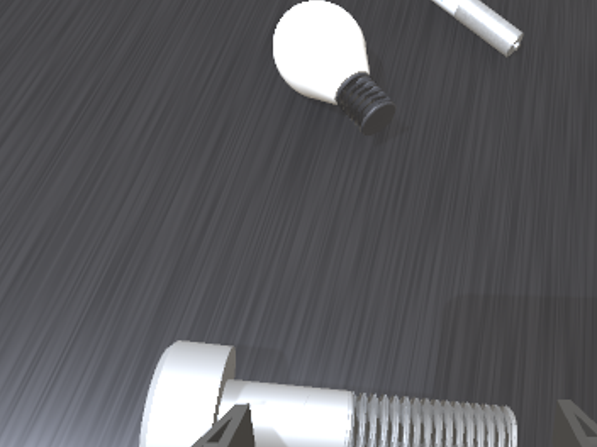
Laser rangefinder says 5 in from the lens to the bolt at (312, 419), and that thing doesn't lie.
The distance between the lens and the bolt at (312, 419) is 5 in.
